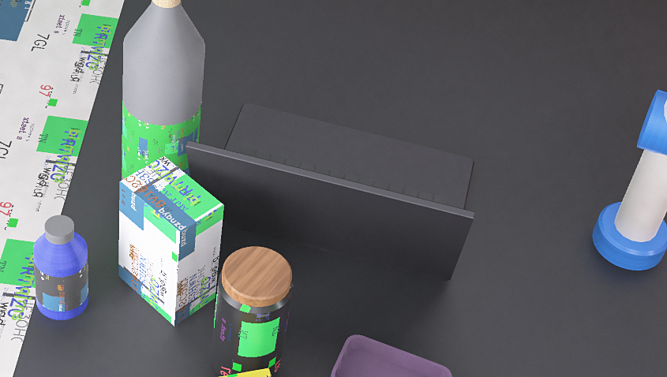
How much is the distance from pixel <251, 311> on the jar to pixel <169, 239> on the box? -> About 0.12 metres
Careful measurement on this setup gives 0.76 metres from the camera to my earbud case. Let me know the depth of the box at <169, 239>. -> About 1.29 metres
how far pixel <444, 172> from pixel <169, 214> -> About 0.44 metres
